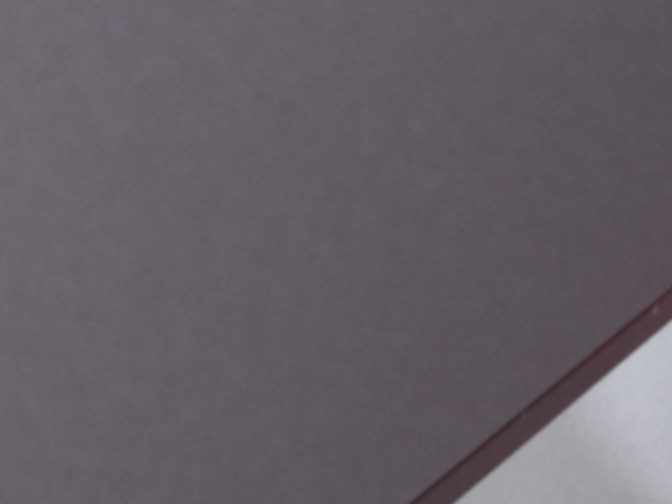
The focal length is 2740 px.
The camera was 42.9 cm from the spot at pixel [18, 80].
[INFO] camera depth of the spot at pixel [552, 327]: 63.7 cm
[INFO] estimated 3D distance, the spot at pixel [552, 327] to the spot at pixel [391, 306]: 8.2 cm
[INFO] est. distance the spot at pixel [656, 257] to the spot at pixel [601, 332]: 2.5 cm
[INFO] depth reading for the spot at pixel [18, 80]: 42.9 cm
